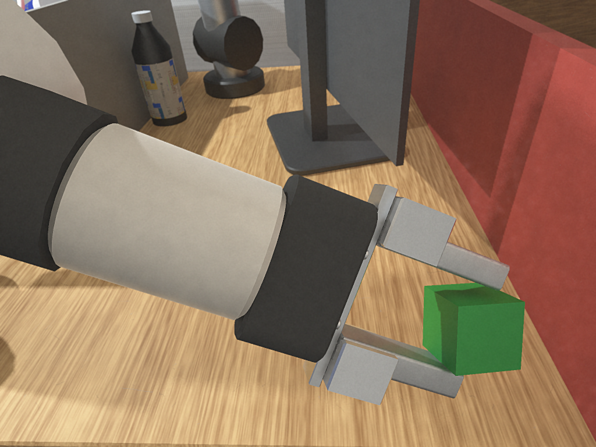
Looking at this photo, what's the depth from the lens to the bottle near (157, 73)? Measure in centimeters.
67.9 cm
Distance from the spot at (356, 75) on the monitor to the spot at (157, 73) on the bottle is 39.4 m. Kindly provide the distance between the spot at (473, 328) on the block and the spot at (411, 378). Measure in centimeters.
3.7 cm
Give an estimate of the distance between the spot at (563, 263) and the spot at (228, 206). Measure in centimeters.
25.8 cm
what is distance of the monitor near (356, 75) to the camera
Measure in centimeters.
44.7 cm
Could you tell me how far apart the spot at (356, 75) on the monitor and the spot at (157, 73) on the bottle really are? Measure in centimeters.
It looks closer to 39.4 cm, so I'd double-check that 39.4 m.
